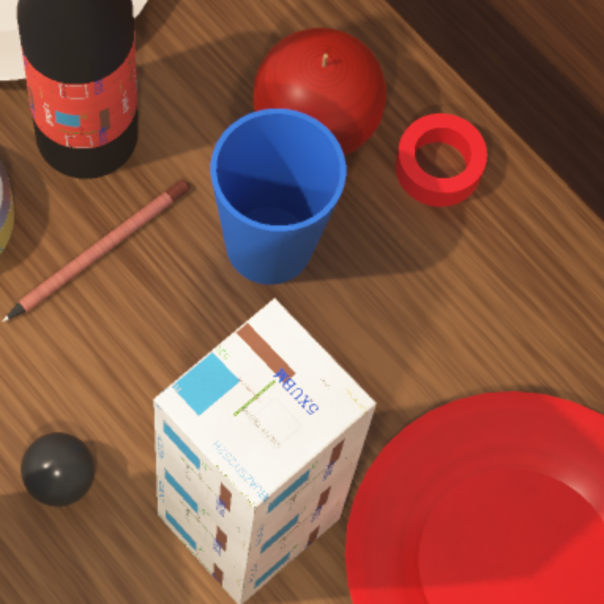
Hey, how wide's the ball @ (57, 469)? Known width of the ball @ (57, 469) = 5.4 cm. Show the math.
Real size: about 5.4 cm, as given
No estimate is needed, so the answer is 5.4 cm.
